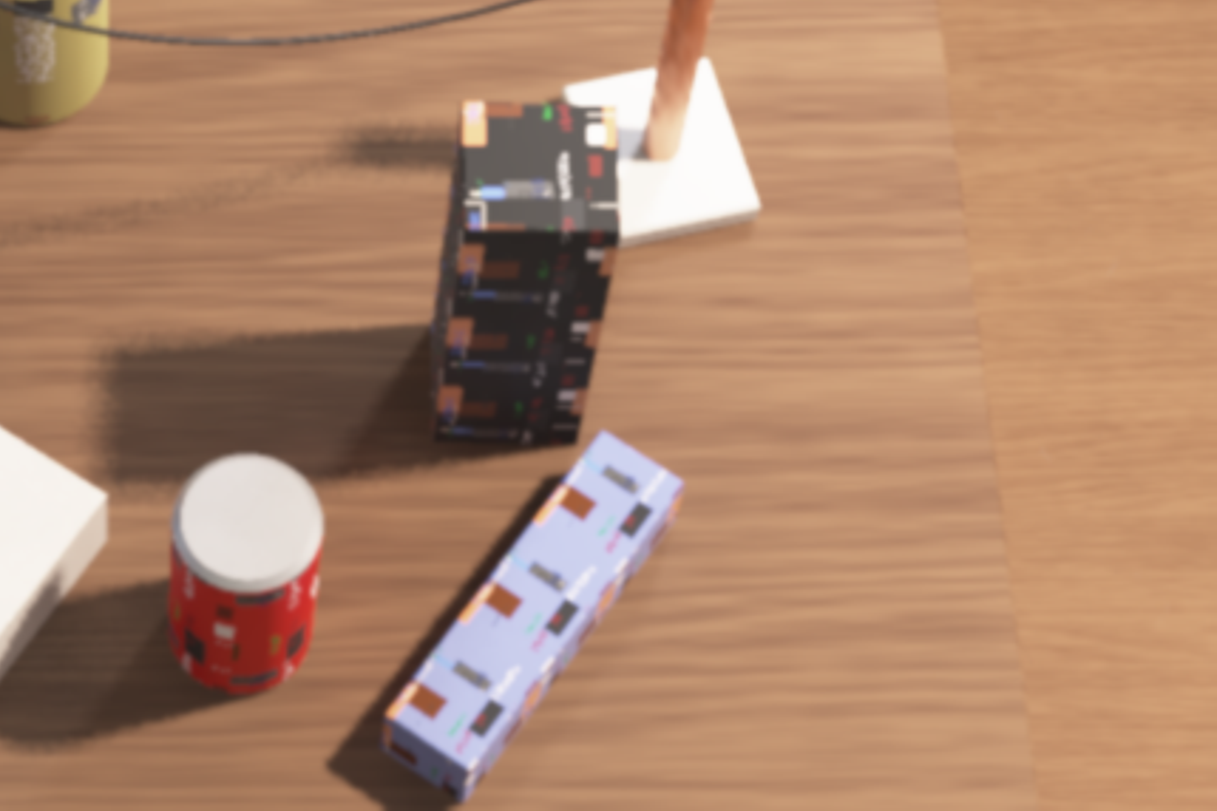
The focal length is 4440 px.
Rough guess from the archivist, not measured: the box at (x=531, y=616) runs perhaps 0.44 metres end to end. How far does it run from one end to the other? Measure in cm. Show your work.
Depth ≈ 202.4 cm
Edges: (416, 770), (646, 460)
Size in pixels = √((646 − 416)² + (770 − 460)²) = 386 px
Physical size = depth × size in pixels / focal length = 202.4 × 386 / 4440 = 17.6 cm
